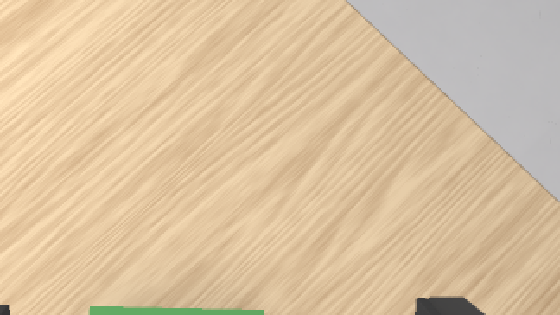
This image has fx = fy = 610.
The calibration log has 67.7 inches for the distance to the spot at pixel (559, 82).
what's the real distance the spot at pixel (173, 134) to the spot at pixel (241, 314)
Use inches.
4.8 inches
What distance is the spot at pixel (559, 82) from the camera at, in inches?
67.7 inches
